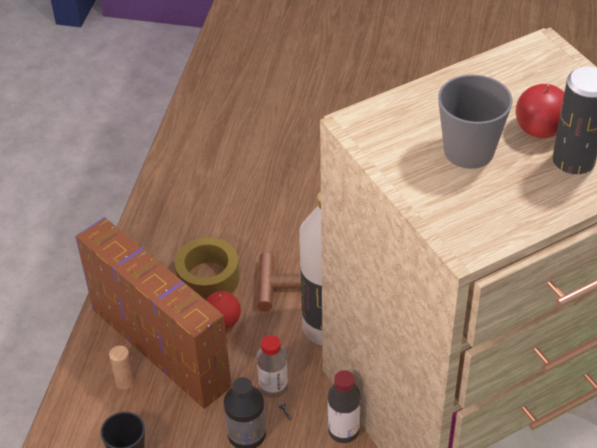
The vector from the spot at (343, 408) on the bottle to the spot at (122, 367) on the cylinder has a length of 1.2 ft.
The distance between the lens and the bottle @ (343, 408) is 5.8 ft.
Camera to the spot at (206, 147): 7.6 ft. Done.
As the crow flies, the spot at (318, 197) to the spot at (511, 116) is 1.2 ft.
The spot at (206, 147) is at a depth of 7.6 ft.
